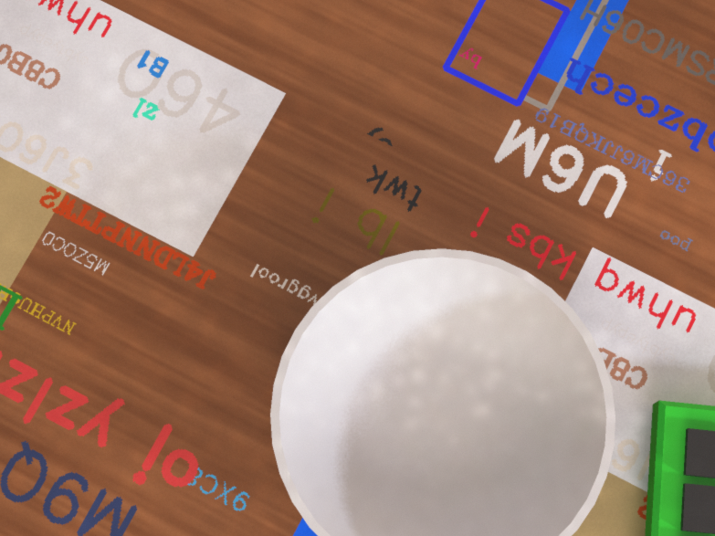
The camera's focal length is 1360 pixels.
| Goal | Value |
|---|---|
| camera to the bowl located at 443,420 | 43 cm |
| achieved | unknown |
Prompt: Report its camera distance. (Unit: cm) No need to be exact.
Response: 48 cm

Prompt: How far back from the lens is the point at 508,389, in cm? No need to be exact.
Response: 48 cm

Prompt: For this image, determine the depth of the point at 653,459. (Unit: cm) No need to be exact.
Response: 47 cm

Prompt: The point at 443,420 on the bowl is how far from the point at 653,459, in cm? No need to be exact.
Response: 7 cm

